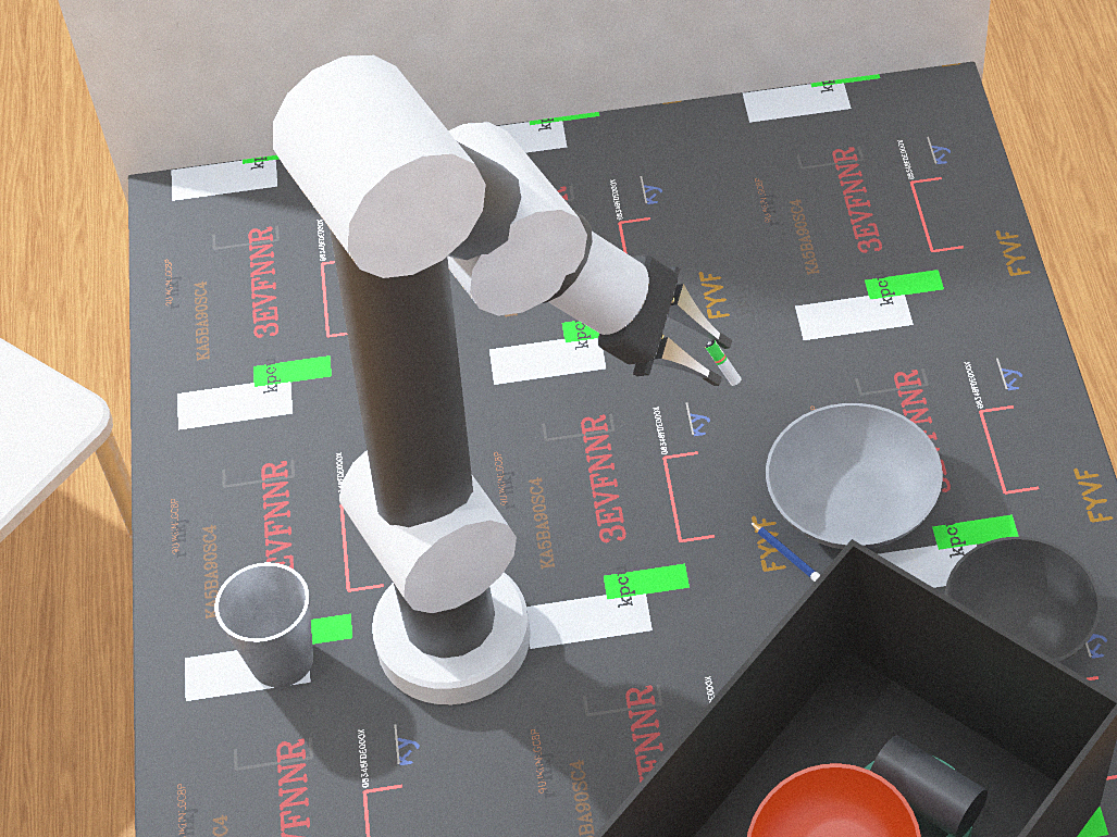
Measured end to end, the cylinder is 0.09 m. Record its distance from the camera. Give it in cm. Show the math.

Real size ≈ 9.0 cm (as stated)
Endpoints: (877, 754), (977, 817)
Size in pixels = √((977 - 877)² + (817 - 754)²) = 118 px
Focal length ≈ 2220 px
Distance from the camera = focal length × real size / size in pixels = 2220 × 9.0 / 118 = 169.3 cm
